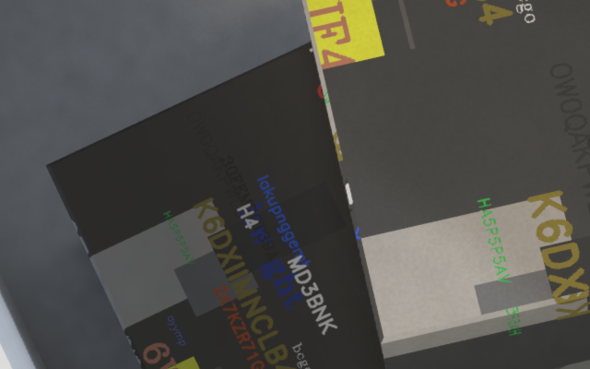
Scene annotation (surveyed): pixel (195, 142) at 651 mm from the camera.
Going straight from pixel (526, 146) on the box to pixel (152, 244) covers 96 mm.
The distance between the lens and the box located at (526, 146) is 600 mm.
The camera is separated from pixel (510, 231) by 590 mm.
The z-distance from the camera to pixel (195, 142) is 651 mm.
